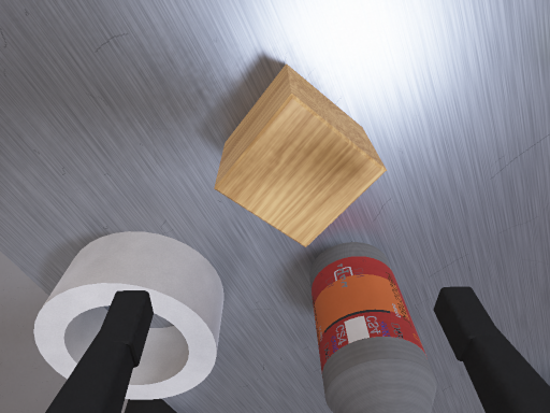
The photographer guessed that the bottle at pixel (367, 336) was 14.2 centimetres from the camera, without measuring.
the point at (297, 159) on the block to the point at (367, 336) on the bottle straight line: 9.8 centimetres
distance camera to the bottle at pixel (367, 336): 19.6 centimetres
